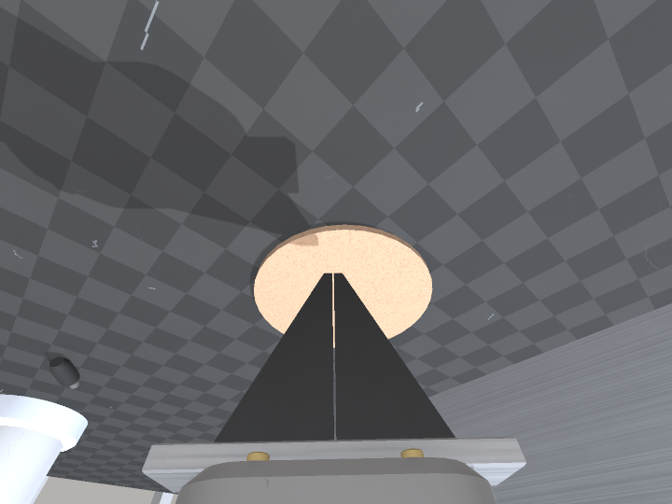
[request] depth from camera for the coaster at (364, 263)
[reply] 14.6 cm
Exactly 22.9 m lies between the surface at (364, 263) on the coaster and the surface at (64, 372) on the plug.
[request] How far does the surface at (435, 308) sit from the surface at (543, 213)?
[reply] 7.6 cm
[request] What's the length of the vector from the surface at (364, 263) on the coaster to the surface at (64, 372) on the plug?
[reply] About 22.9 cm, going by the photo. Is 22.9 m a typo?
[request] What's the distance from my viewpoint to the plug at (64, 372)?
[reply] 20.5 cm
